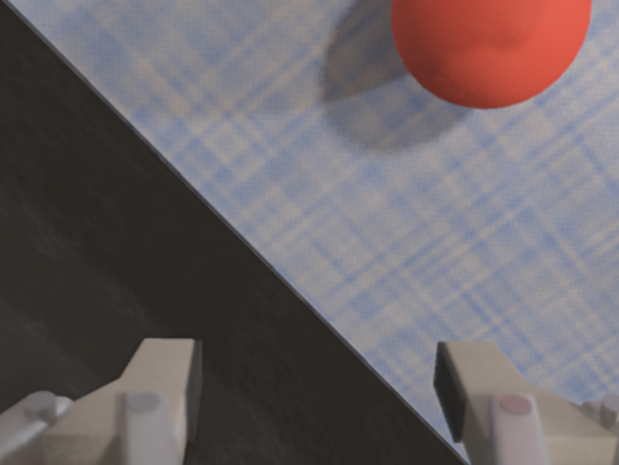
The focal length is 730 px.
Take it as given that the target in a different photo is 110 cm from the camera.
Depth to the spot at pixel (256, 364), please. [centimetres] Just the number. 41.8
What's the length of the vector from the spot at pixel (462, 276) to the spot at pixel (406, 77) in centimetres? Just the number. 6.3
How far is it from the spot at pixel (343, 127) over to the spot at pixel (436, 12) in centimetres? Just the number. 5.4
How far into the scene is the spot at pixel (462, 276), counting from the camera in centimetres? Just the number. 21.8
